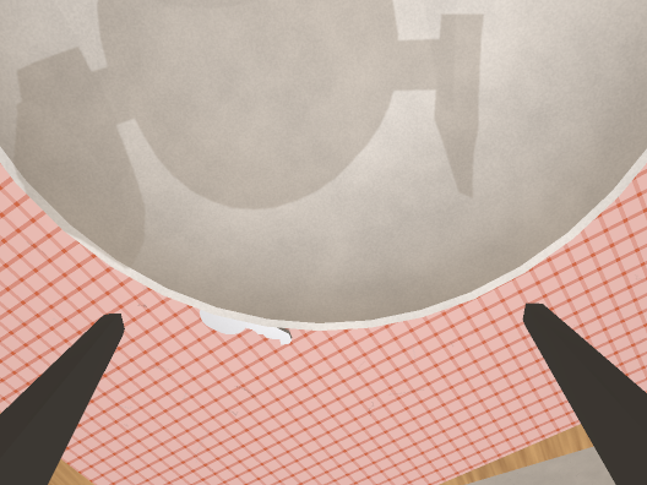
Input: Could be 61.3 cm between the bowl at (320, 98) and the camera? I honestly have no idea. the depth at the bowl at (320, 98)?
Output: 16.1 cm.
